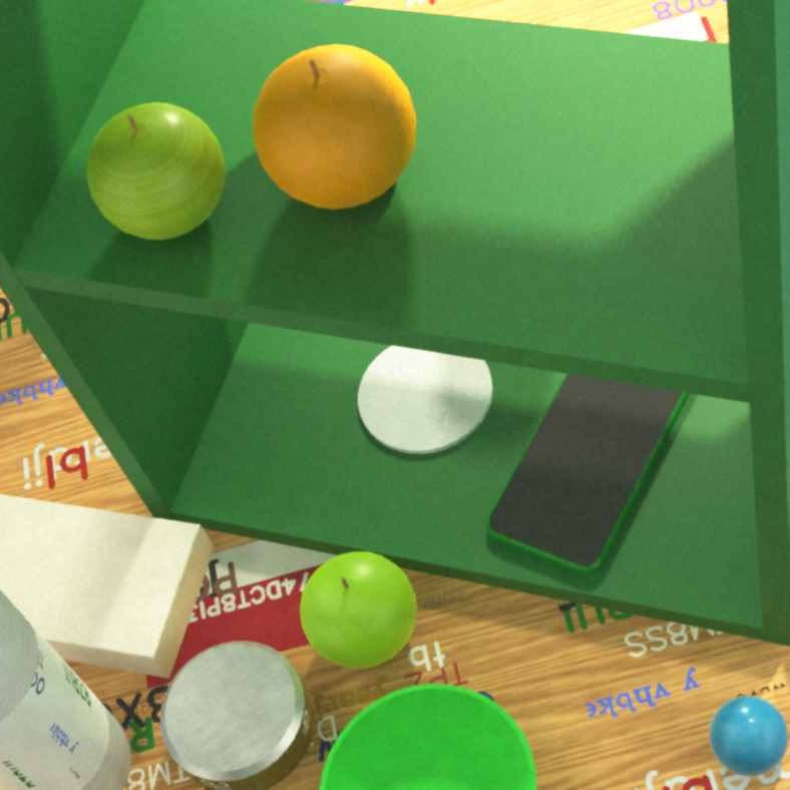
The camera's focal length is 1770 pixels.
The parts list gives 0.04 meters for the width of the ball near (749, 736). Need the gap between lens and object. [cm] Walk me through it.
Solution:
True size ≈ 4.0 cm (from the question)
Edges: (709, 735), (788, 735)
Apparent size = 788 - 709 = 79 px
Depth = focal length * true size / apparent size = 1770 * 4.0 / 79 = 89.6 cm
